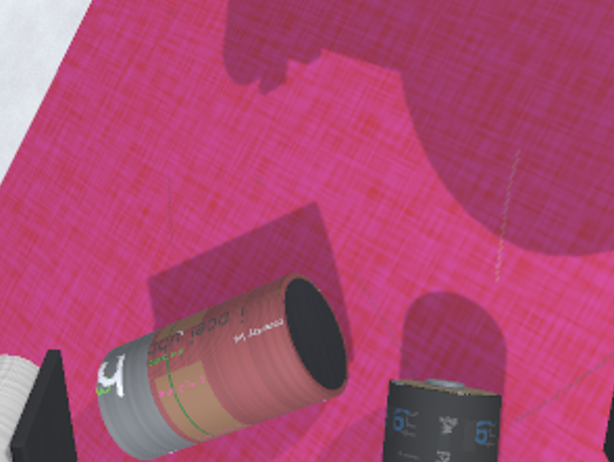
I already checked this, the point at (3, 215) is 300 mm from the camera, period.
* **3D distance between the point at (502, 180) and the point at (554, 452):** 68 mm
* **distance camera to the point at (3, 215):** 300 mm
